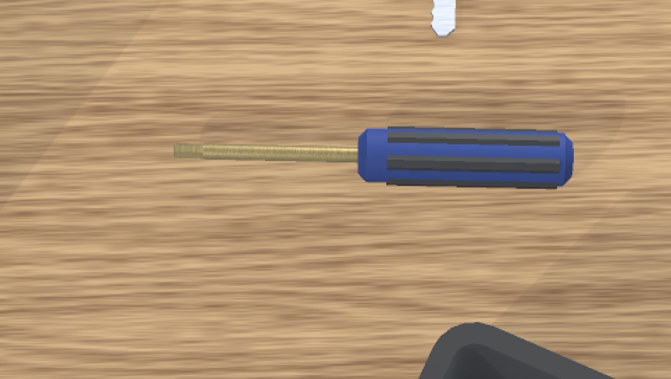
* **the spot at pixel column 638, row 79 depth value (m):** 0.59
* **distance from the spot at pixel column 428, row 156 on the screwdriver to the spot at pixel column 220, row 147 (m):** 0.07
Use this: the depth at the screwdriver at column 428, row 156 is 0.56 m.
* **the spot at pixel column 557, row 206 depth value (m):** 0.57
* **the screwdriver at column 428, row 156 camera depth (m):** 0.56
